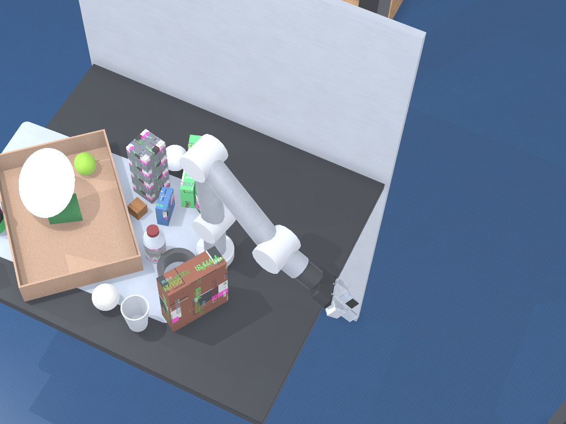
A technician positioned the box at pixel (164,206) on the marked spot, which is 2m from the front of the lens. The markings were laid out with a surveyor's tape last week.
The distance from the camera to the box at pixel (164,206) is 2m.
